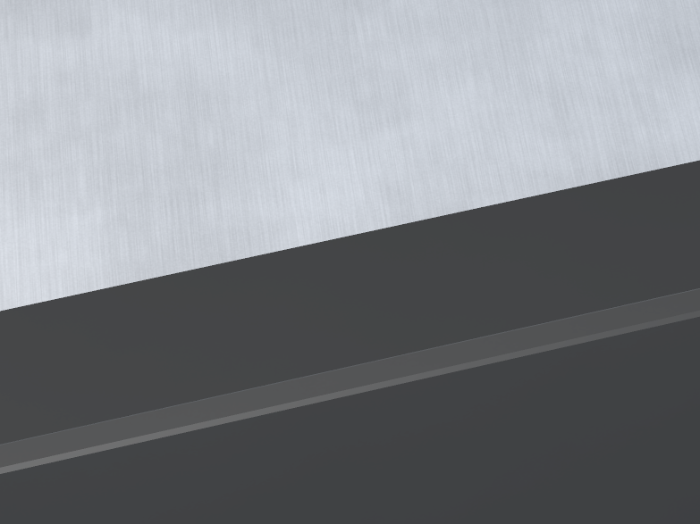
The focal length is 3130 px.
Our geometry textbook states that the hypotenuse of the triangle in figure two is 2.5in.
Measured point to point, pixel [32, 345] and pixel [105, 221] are 2.8in apart.
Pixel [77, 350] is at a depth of 39.5in.
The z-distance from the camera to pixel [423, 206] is 41.9in.
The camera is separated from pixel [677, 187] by 41.3in.
